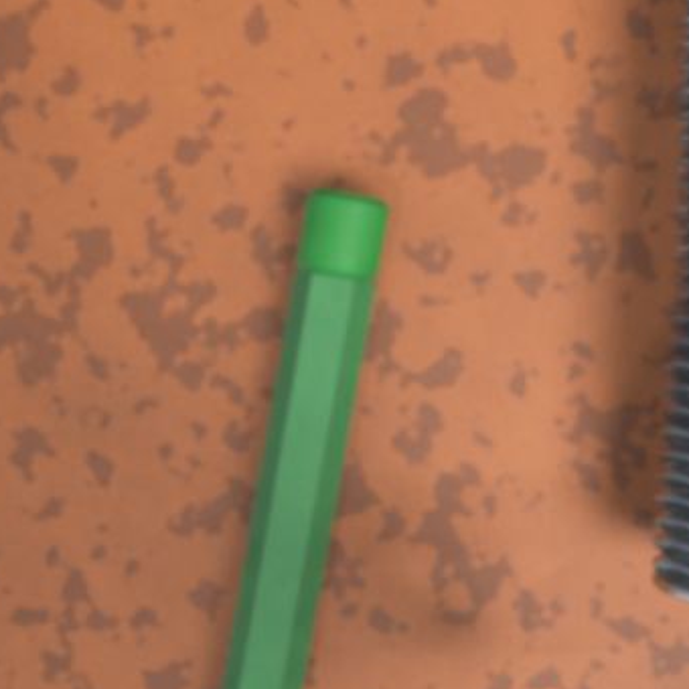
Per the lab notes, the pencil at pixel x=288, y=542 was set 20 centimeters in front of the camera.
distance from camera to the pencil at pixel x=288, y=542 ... 20 centimeters
